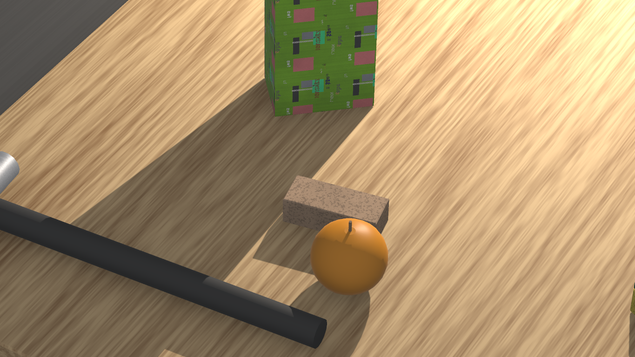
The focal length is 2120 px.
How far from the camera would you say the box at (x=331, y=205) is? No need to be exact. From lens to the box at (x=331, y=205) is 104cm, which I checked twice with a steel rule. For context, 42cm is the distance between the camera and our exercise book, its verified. 104cm
